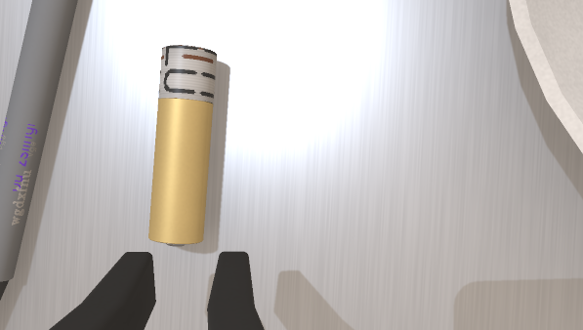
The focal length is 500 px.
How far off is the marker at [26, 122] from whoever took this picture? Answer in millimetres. 135 mm
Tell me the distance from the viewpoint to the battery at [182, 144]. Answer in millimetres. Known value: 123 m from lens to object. Roughly 123 mm. The 123 m figure must have the wrong number or unit.
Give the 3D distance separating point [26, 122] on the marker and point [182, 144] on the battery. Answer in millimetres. 48 mm
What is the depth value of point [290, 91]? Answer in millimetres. 133 mm
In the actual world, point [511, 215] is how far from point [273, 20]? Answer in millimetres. 78 mm
